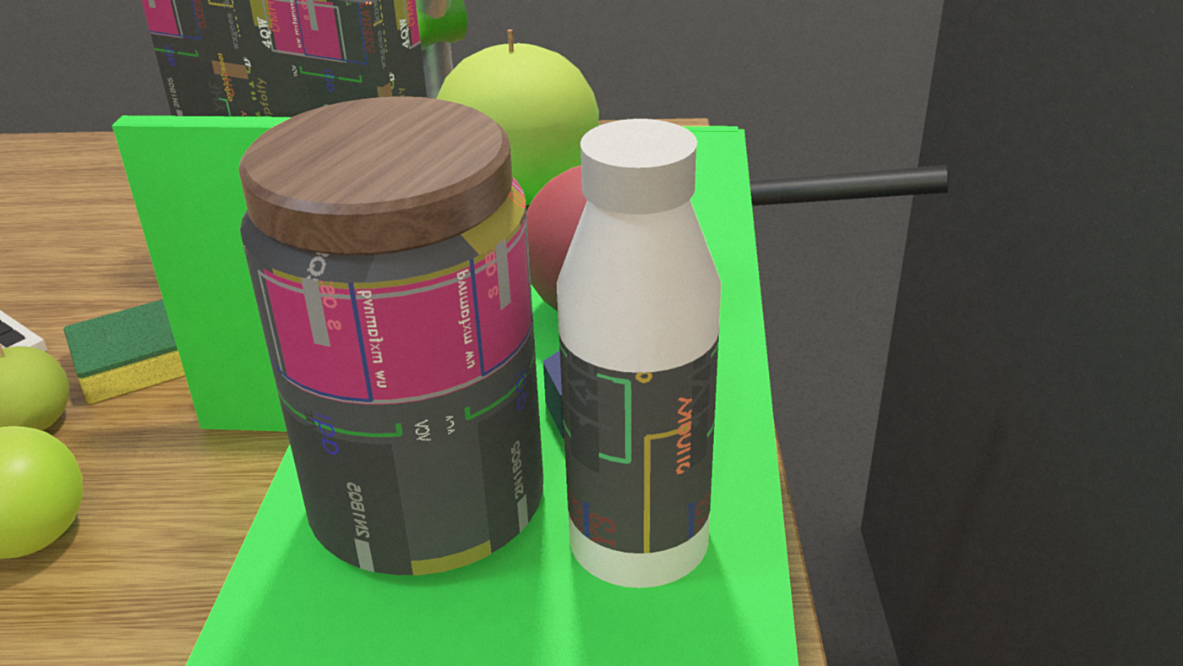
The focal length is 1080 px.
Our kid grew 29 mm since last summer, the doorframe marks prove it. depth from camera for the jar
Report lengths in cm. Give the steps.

Actual size ≈ 7.7 cm
Opposite edges: (271, 365), (532, 304)
Apparent size = √((532 - 271)² + (365 - 304)²) = 268 px
Depth = focal length · actual size / apparent size = 1080 · 7.7 / 268 = 31.0 cm
